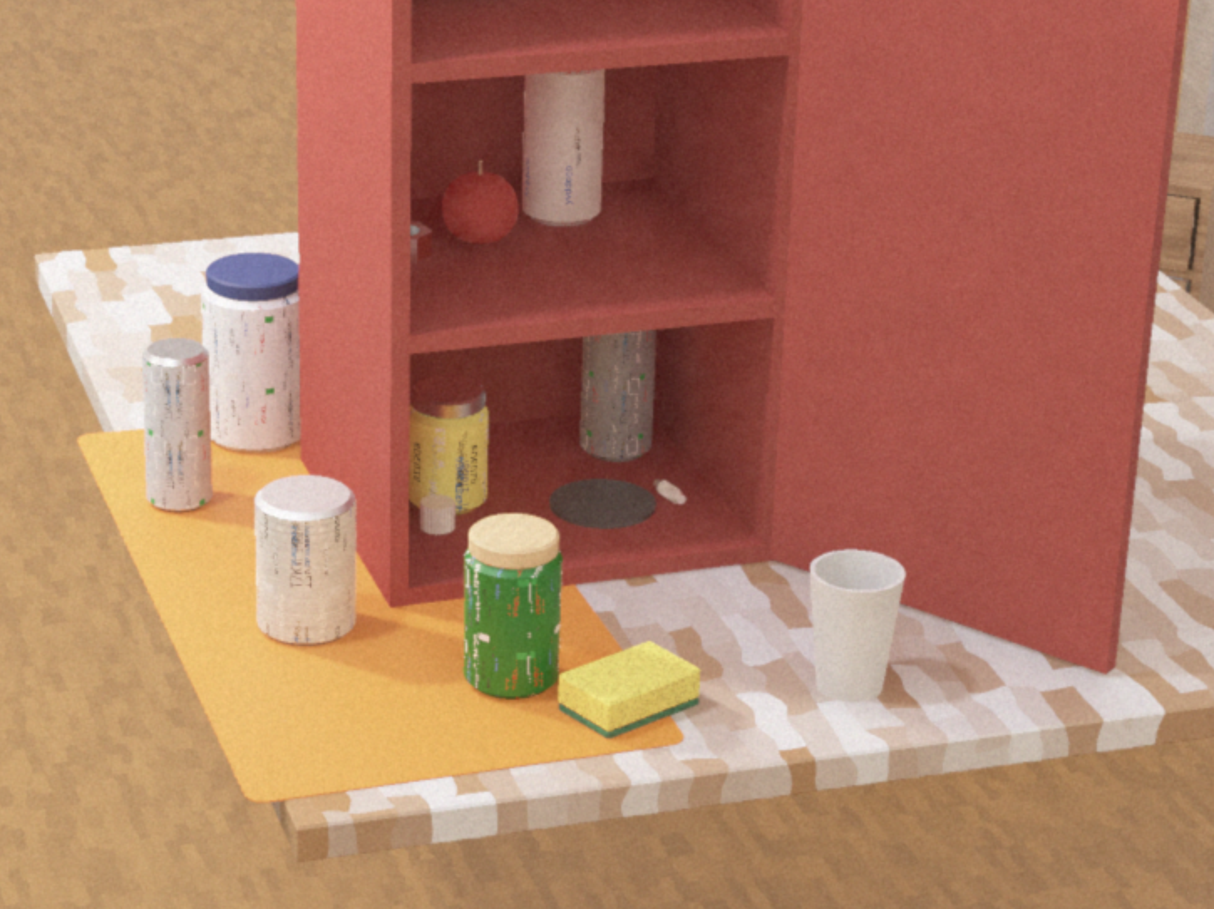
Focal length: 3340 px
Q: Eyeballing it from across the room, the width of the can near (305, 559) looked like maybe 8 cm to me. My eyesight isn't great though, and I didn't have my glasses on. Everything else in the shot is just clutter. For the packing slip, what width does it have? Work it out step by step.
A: Depth ≈ 247.2 cm
Edges: (257, 560), (354, 560)
Size in the image = 354 - 257 = 97 px
Actual size = depth * size in the image / focal length = 247.2 * 97 / 3340 = 7.2 cm
